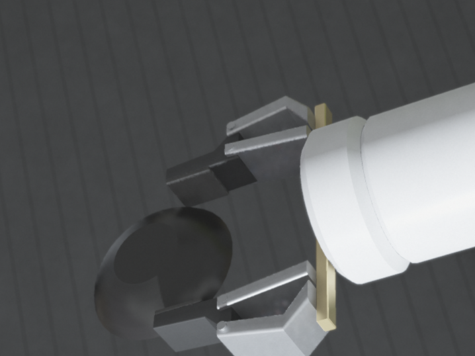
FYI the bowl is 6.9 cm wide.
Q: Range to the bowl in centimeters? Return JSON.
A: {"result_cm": 60.8}
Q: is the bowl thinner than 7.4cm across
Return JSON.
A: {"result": true}
